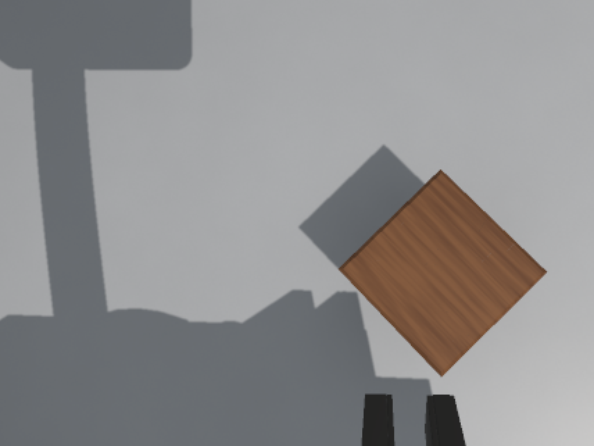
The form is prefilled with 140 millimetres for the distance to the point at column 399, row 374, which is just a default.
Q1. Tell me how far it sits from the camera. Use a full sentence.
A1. The point at column 399, row 374 has a depth from the camera of 198 millimetres.

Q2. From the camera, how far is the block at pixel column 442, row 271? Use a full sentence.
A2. Seen from the camera, the block at pixel column 442, row 271 lies at a depth of 160 millimetres.

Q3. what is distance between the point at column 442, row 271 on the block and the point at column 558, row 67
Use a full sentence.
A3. The vector from the point at column 442, row 271 on the block to the point at column 558, row 67 has a length of 93 millimetres.

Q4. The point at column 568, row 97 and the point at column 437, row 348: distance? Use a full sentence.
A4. The straight-line distance between the point at column 568, row 97 and the point at column 437, row 348 is 102 millimetres.

